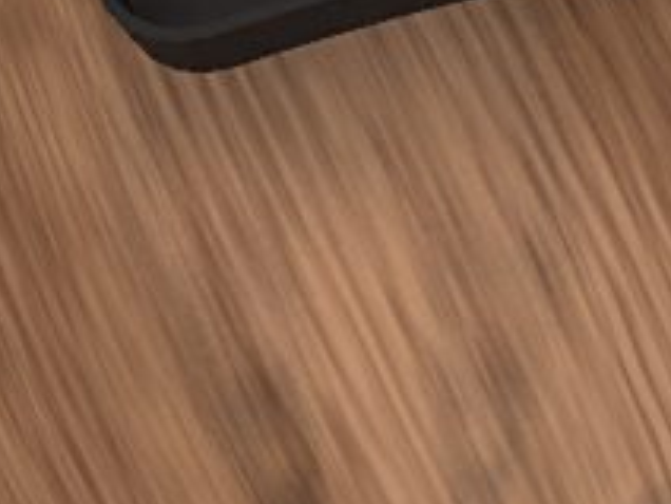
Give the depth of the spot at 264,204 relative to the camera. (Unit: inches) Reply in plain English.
6.3 inches, roughly.
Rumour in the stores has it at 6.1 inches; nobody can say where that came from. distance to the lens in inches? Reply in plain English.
Roughly 6.3 inches from the viewpoint.
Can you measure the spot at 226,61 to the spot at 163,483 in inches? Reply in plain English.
Looks like 3.7 inches.
